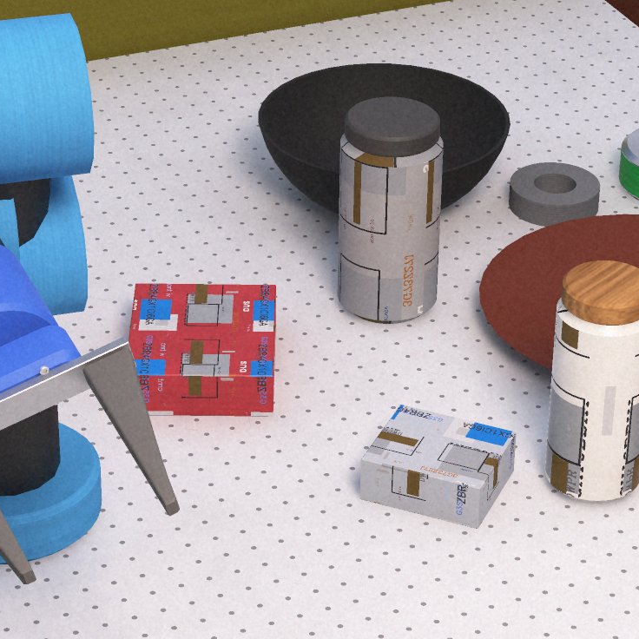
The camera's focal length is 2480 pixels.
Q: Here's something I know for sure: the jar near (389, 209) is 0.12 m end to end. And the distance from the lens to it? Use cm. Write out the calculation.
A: Physical span = 12.0 cm (your figure)
Endpoints: (385, 323), (393, 97)
Span in the image = √((393 - 385)² + (323 - 97)²) = 226 px
Distance from the camera = focal length · physical span / span in the image = 2480 · 12.0 / 226 = 131.7 cm
